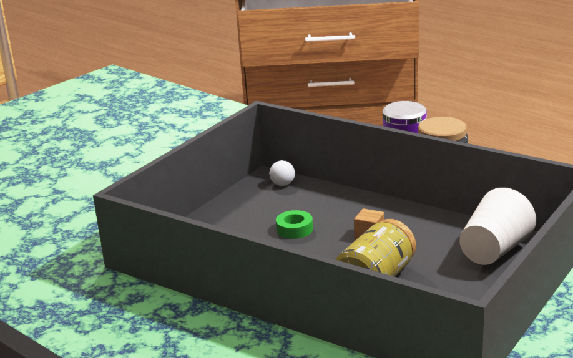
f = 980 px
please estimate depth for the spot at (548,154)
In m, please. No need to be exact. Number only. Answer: 3.3
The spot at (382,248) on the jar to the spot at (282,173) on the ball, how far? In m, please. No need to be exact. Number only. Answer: 0.4
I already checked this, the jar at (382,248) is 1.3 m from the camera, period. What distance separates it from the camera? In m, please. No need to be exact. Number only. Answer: 1.3
